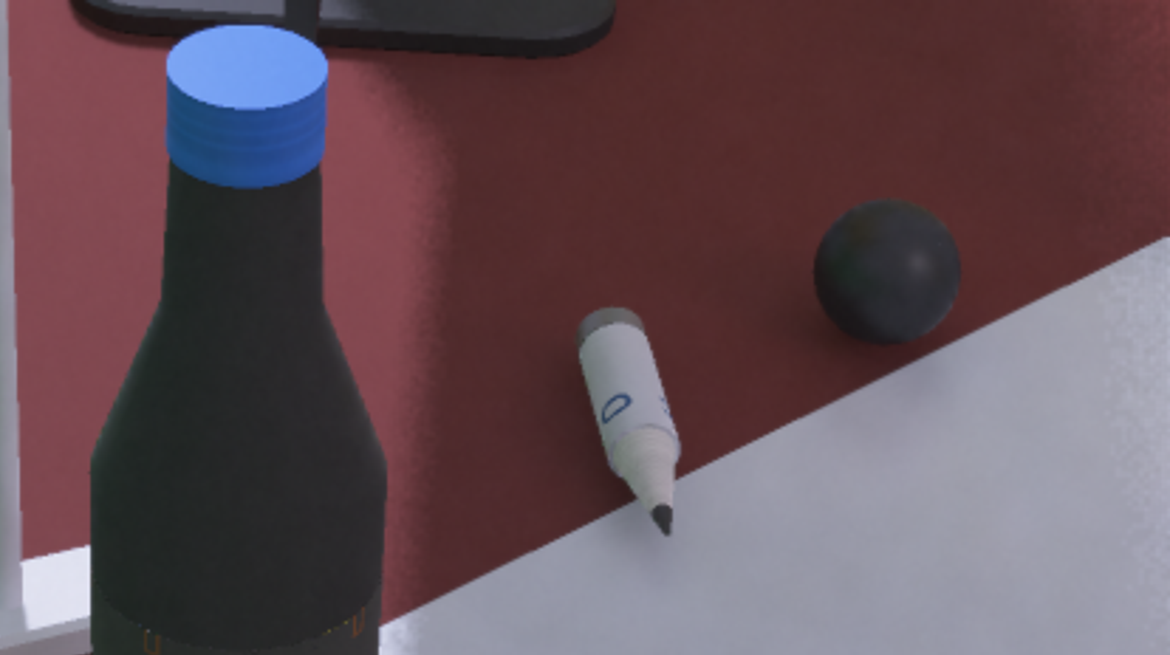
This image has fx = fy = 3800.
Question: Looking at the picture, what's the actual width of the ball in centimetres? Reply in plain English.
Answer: 3.8 cm

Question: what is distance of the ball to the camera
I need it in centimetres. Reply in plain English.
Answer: About 101.5 cm from the camera.

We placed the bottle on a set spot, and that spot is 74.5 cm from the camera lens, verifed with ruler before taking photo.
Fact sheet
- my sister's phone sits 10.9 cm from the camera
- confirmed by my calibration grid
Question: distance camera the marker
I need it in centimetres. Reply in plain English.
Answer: 98.6 cm from the camera.

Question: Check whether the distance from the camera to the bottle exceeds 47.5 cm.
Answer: Yep.

